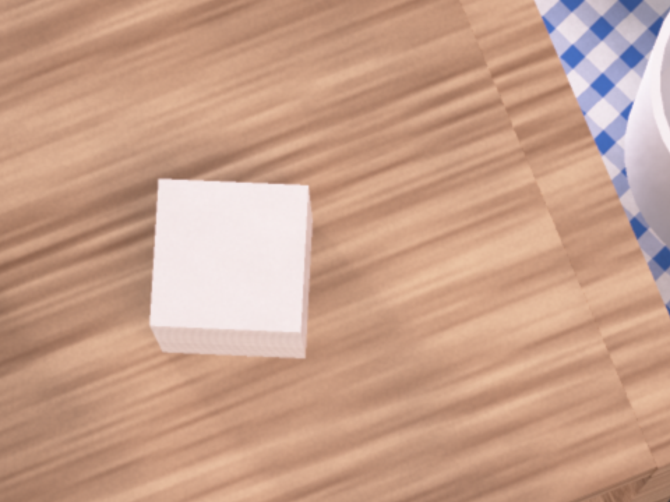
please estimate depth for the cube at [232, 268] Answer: Maybe 47 cm.
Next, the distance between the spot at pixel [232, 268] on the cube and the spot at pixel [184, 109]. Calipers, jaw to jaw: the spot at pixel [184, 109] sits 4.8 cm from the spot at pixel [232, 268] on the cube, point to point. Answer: Straight line: 4.8 cm.
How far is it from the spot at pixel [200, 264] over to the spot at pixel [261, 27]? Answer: Straight line: 6.1 cm.
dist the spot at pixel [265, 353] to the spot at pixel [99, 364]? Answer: Straight line: 3.2 cm.
